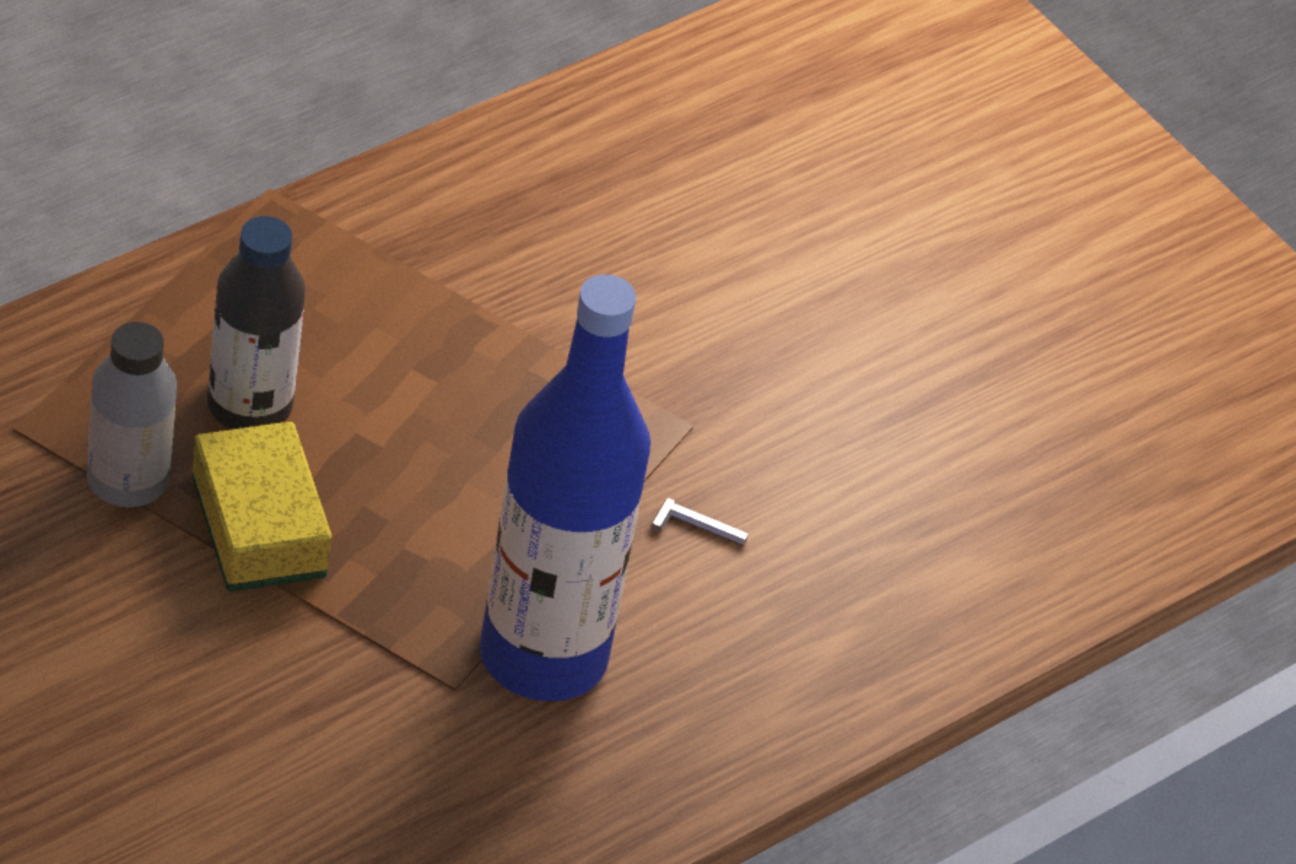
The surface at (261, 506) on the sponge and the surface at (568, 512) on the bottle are 23 cm apart.
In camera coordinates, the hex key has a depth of 274 cm.
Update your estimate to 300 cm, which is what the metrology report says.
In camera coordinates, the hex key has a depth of 300 cm.
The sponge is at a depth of 291 cm.
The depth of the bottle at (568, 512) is 275 cm.
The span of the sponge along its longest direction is 11 cm.
